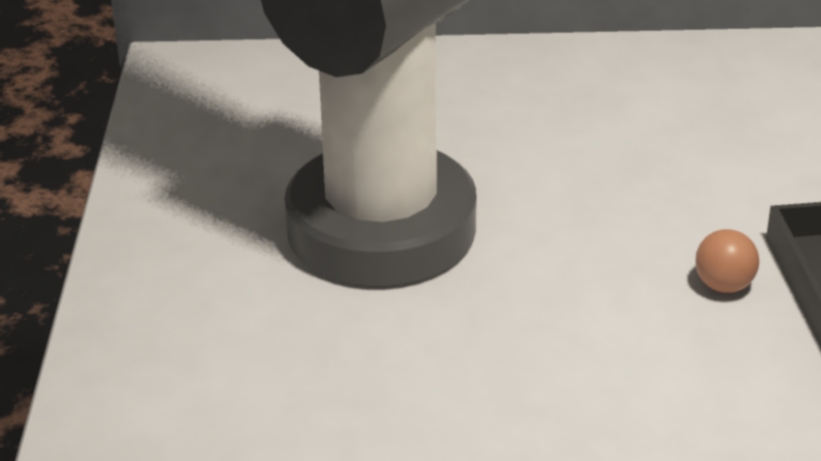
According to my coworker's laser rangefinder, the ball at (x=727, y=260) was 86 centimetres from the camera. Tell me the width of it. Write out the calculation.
Distance from the camera = 86.0 cm (your figure)
Endpoints: (695, 260), (758, 260)
Size in pixels = 758 - 695 = 63 px
Focal length ≈ 1500 px
Actual size = distance from the camera · size in pixels / focal length = 86.0 · 63 / 1500 = 3.6 cm
